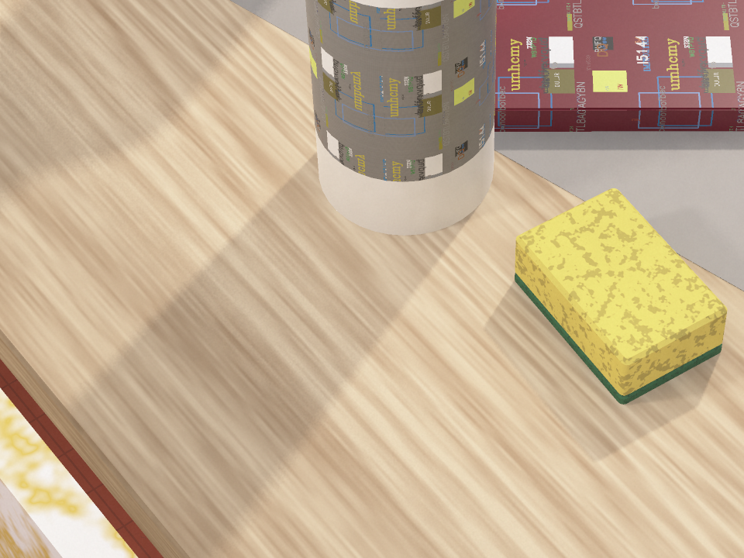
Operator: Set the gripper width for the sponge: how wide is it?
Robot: 0.065 meters
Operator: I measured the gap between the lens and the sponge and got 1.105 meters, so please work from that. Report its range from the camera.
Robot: 1.105 meters
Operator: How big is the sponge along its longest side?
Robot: 0.101 meters
